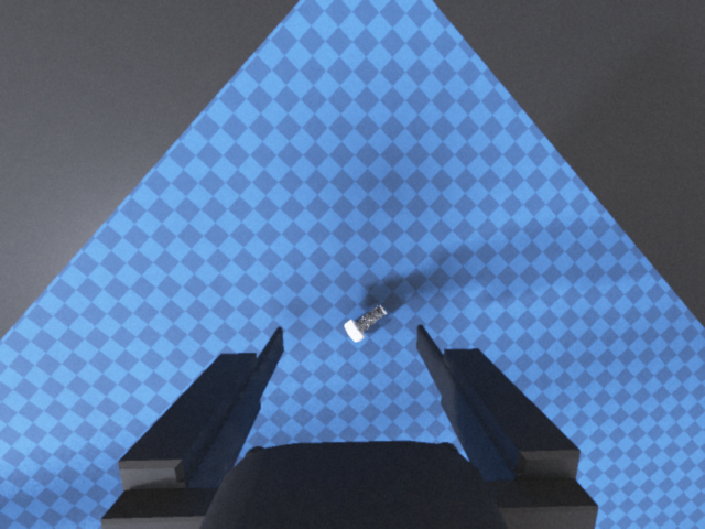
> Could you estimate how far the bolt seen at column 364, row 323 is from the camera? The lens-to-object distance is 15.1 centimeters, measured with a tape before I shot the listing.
15.1 centimeters
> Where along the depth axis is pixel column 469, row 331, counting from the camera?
Roughly 16.6 centimeters
